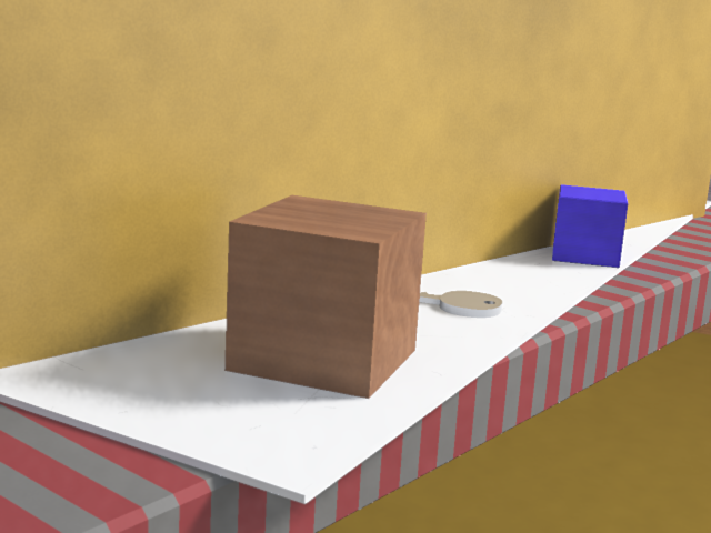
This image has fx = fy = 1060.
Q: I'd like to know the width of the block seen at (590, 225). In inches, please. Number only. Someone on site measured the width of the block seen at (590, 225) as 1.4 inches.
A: 1.4
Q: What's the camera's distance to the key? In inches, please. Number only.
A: 18.2
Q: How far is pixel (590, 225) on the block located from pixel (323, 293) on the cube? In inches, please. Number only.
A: 9.2
